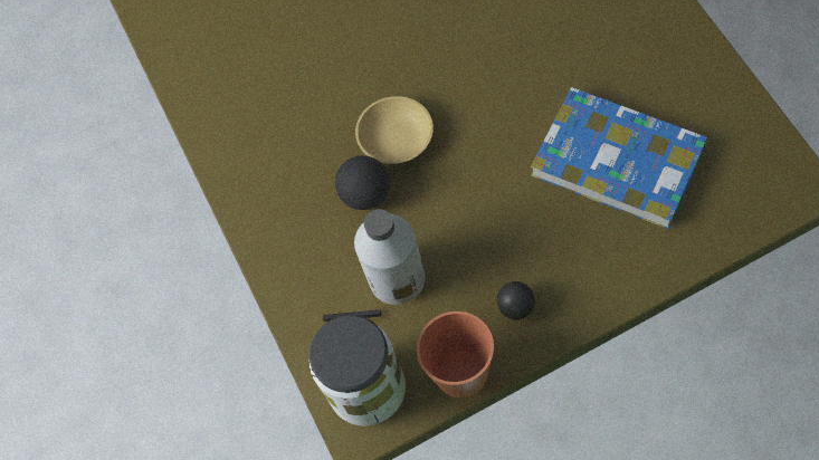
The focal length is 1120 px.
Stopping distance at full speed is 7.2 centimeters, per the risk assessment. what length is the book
about 17.7 centimeters

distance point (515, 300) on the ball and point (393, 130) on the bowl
about 28.5 centimeters

